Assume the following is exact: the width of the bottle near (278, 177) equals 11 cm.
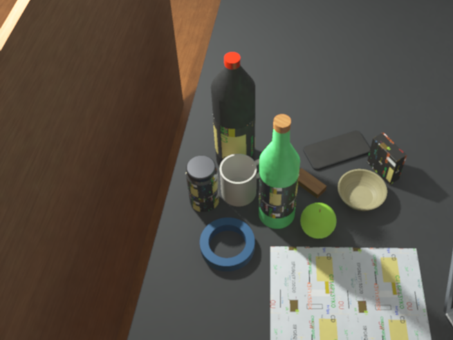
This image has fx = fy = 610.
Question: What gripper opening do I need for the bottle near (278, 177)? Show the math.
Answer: Real size ≈ 11.0 cm (as stated)
No estimate is needed, so the answer is 11.0 cm.
